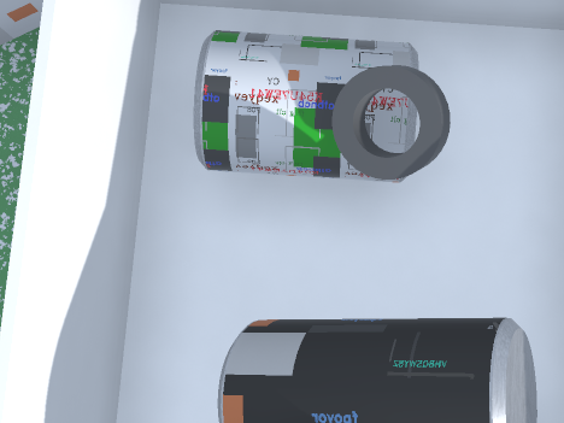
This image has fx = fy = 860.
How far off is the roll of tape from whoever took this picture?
40.5 cm

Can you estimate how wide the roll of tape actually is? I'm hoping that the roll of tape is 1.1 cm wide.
5.4 cm

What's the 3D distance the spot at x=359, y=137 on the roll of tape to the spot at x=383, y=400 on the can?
12.8 cm

